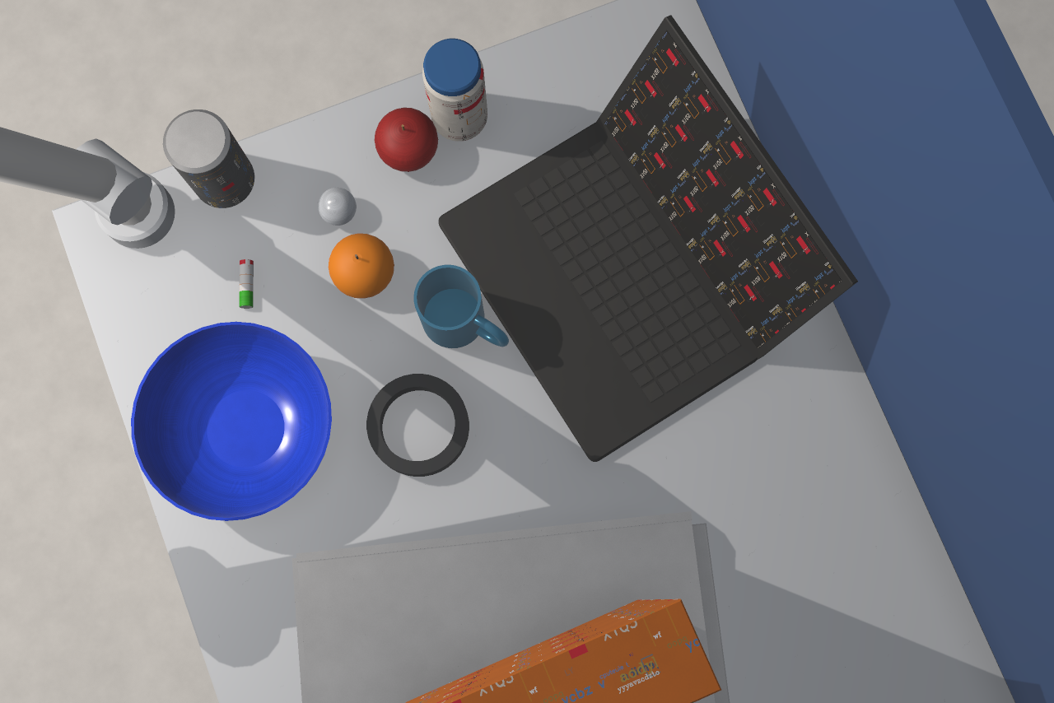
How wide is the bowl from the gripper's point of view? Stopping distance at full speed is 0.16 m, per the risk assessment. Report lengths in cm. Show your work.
Depth ≈ 127.8 cm
Edge pixels: (131, 421), (331, 421)
Span in pixels = 331 - 131 = 200 px
Focal length ≈ 1290 px
True span = depth · span in pixels / focal length = 127.8 · 200 / 1290 = 19.8 cm
